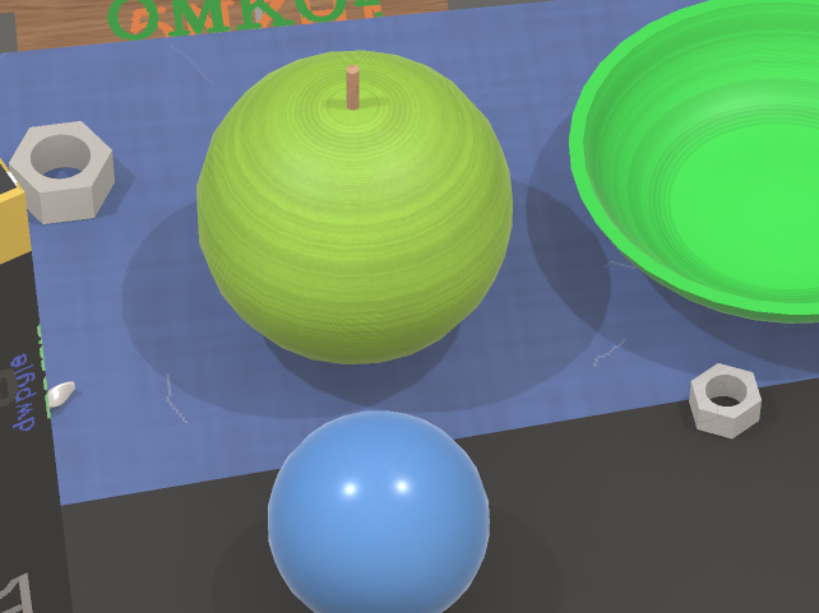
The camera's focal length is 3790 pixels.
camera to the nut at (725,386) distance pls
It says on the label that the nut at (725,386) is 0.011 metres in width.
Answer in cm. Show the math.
Real span = 1.1 cm (your figure)
Opposite edges: (691, 392), (759, 409)
Span in pixels = sqrt((759 - 691)^2 + (409 - 392)^2) = 70 px
Distance from the camera = focal length * real span / span in pixels = 3790 * 1.1 / 70 = 59.6 cm
